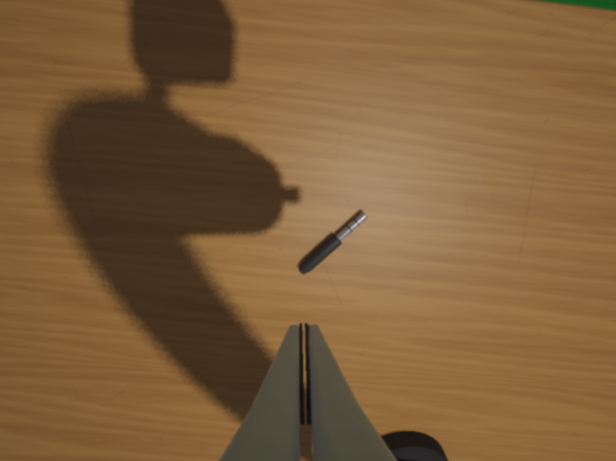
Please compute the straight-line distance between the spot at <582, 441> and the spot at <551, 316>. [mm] About 169mm apart.
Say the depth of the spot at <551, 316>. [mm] Roughly 277mm.
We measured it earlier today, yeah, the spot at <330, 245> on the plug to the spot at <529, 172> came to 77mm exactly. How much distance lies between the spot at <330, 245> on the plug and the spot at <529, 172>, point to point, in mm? Using the given value, 77mm.
